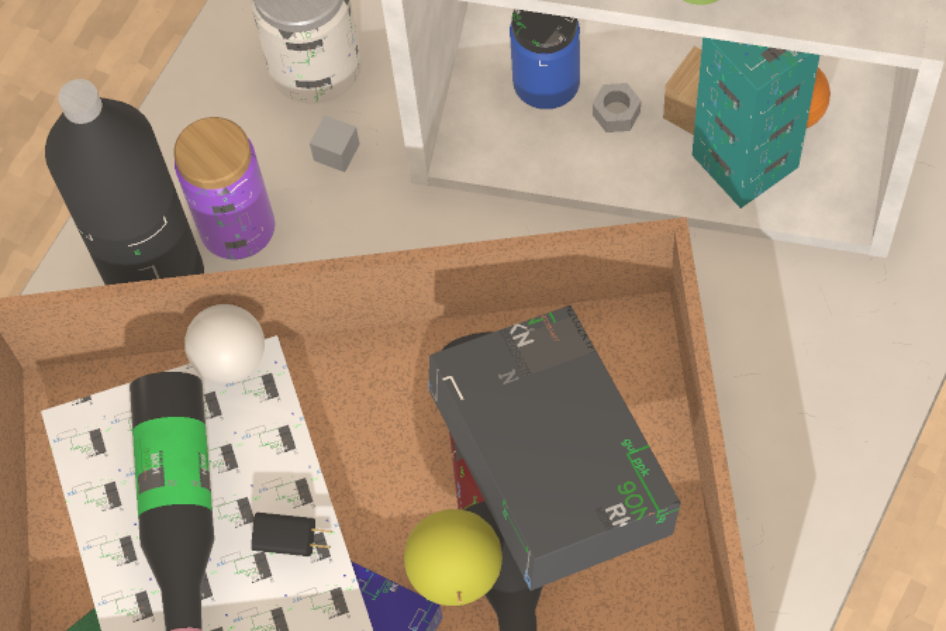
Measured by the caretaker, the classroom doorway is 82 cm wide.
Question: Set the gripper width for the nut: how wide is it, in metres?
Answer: 0.04

